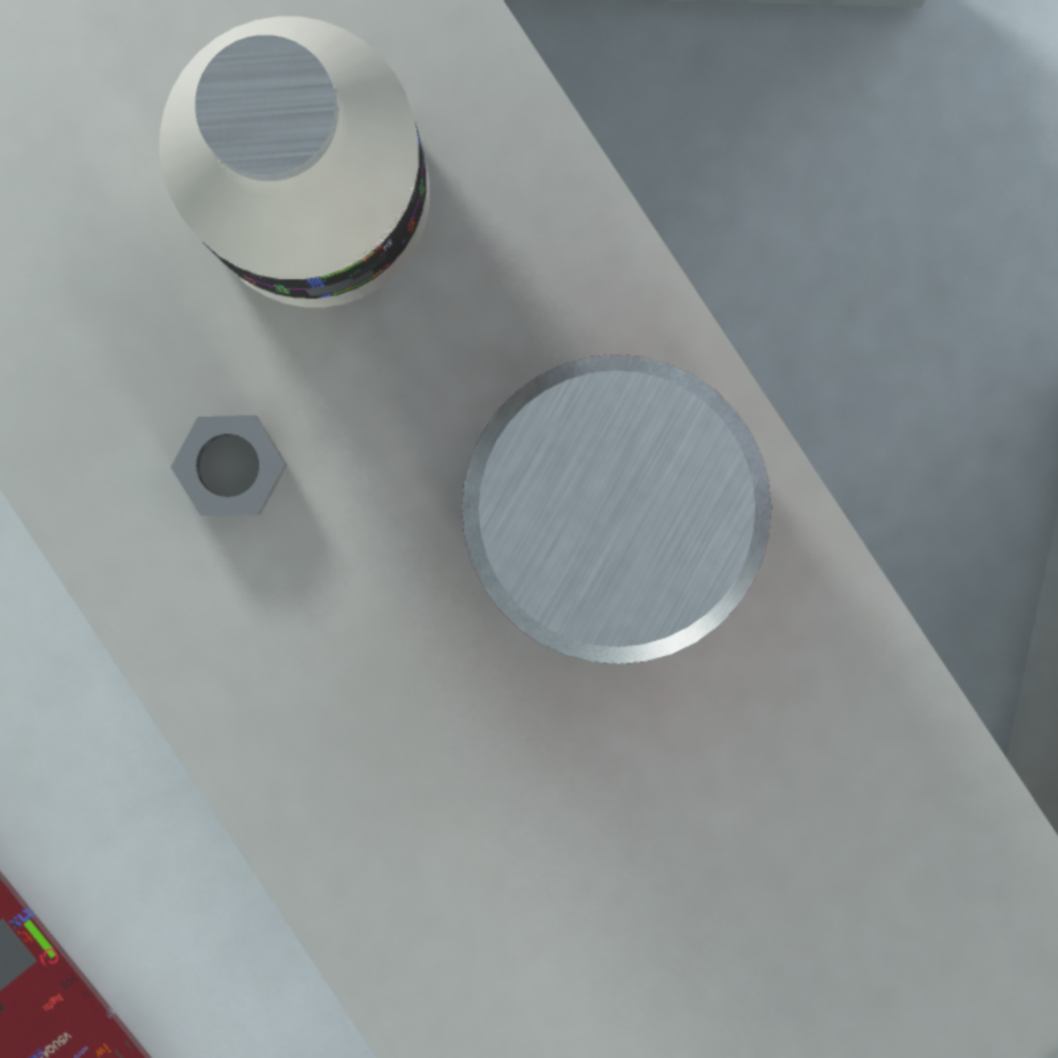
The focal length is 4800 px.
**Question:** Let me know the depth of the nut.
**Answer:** 124.3 cm.

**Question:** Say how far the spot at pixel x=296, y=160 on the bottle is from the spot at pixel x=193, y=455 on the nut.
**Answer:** 22.8 cm.

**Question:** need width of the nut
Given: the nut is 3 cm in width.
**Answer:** 3 cm.

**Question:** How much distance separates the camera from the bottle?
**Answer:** 103.4 cm.

